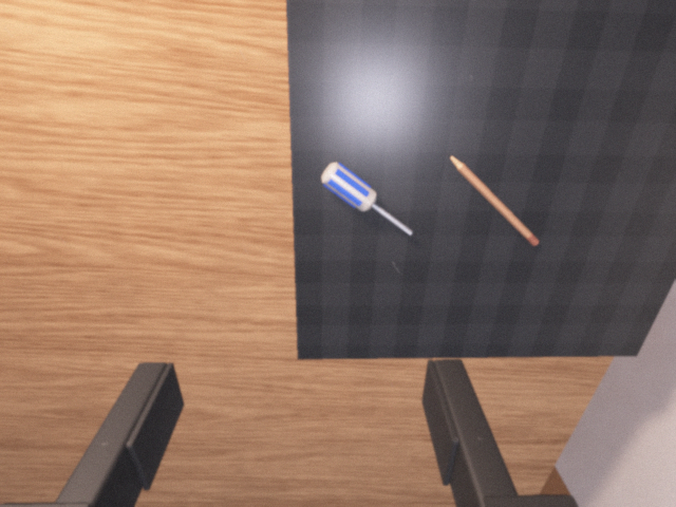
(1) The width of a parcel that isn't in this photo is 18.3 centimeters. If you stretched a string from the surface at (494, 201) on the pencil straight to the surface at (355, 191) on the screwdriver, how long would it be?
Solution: ~13.1 centimeters
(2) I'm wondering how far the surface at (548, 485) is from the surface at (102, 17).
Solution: Just about 260.4 centimeters.
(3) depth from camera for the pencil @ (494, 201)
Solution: Its depth is about 35.2 centimeters.
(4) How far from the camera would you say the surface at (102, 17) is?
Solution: Its depth is about 28.2 centimeters.
